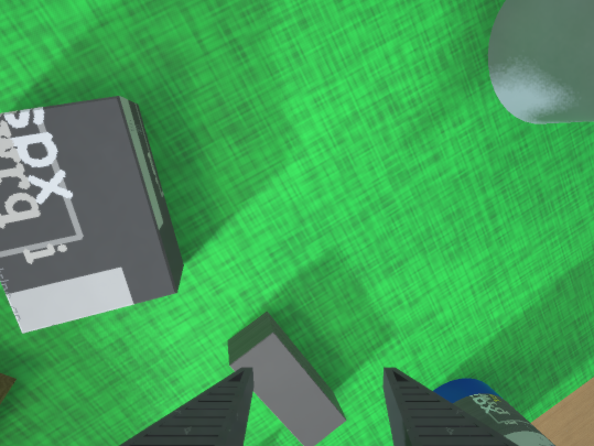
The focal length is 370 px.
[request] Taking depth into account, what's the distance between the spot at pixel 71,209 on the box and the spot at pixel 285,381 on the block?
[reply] 115 mm.
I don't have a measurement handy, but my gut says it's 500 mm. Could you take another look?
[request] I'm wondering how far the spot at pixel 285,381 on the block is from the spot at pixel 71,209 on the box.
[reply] 115 mm.
